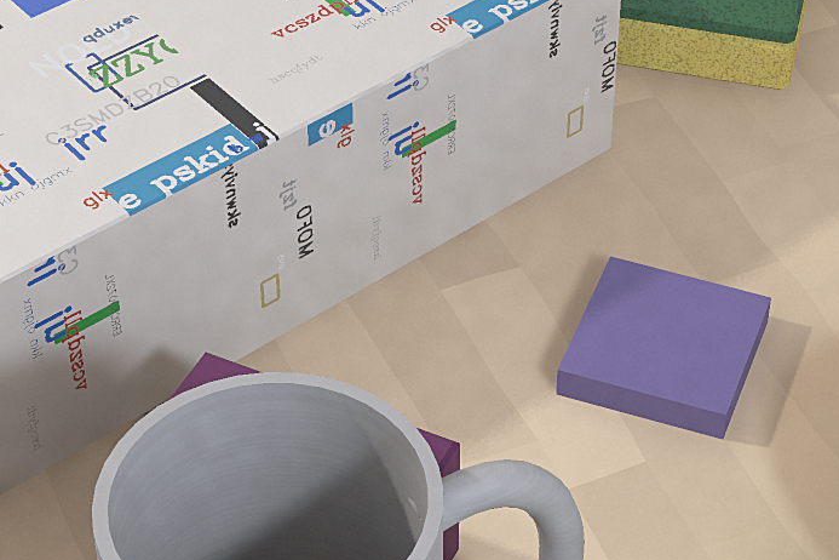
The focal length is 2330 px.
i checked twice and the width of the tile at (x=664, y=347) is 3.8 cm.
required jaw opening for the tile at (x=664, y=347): 3.8 cm.
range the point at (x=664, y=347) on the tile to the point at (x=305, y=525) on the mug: 11.8 cm.
